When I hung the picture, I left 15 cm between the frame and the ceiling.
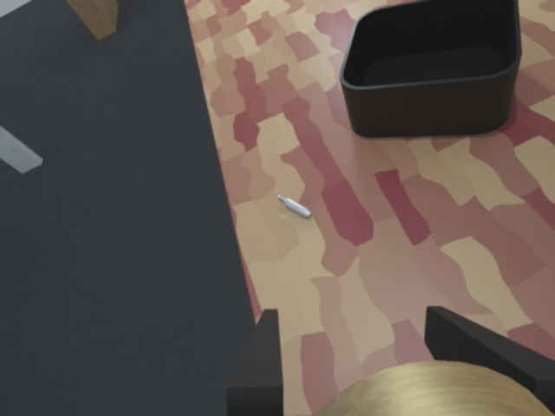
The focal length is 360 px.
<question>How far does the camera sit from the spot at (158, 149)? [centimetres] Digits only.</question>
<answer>163</answer>
